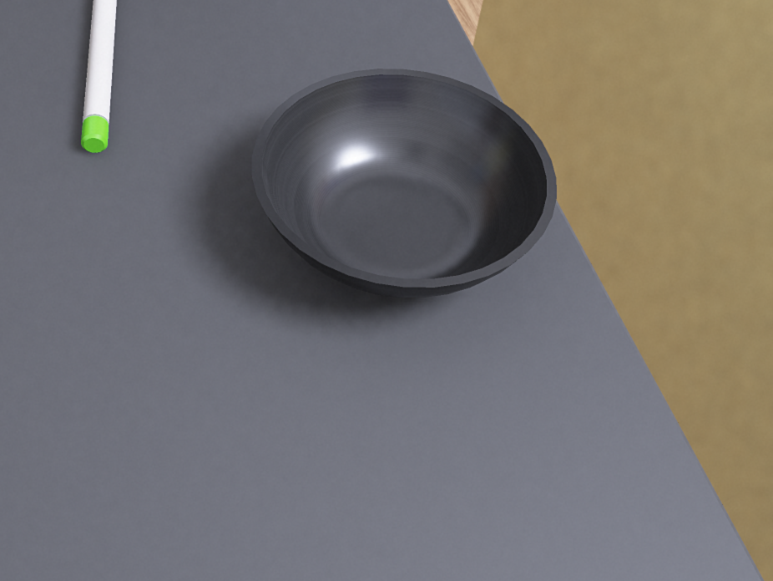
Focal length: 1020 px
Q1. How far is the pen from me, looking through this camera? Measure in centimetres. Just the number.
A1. 37.2

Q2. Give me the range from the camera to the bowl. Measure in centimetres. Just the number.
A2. 34.4

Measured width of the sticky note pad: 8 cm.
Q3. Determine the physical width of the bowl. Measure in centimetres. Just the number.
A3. 9.2

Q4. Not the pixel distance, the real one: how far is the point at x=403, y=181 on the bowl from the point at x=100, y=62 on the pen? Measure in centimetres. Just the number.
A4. 11.9

